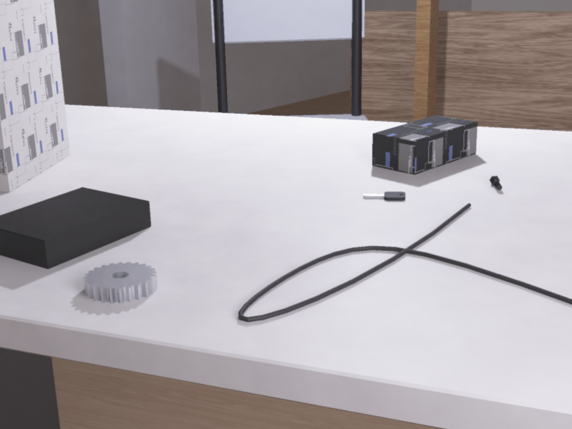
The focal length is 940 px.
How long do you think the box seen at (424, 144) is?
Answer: Roughly 135 mm
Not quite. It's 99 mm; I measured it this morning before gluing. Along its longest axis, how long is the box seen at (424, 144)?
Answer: 99 mm
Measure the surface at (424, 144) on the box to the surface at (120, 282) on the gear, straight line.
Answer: Roughly 331 mm
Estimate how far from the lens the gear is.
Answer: Roughly 559 mm
